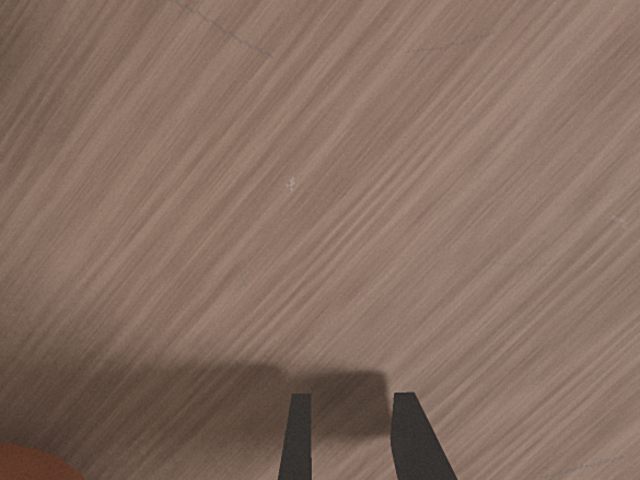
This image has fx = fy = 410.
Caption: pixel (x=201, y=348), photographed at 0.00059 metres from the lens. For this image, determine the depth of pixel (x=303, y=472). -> 0.07 metres
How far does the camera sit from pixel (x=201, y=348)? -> About 0.106 metres, going by the photo. Is 0.00059 metres a typo?
